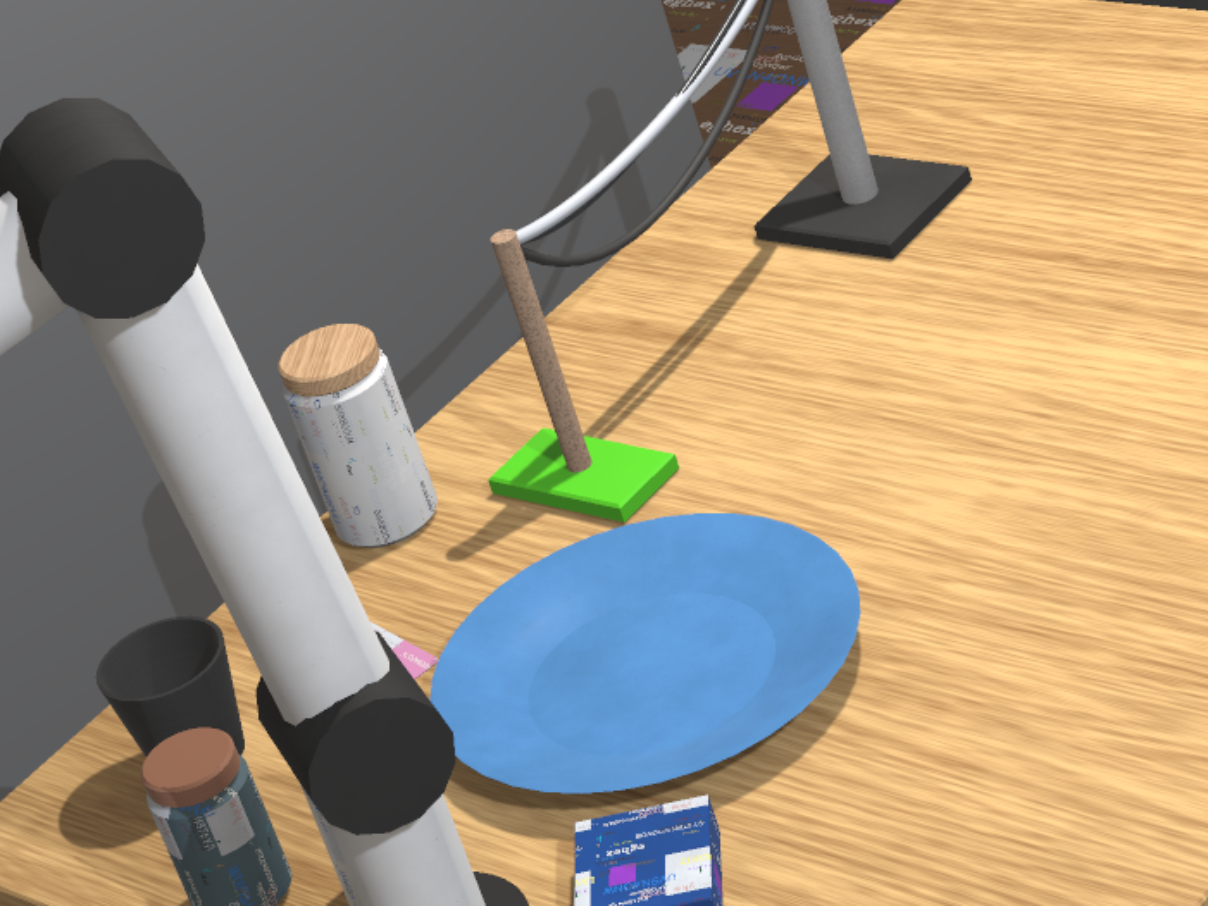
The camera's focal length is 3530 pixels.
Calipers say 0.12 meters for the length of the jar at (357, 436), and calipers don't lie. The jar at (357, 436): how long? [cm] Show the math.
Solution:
Physical size = 12.0 cm (as stated)
No estimate is needed, so the answer is 12.0 cm.
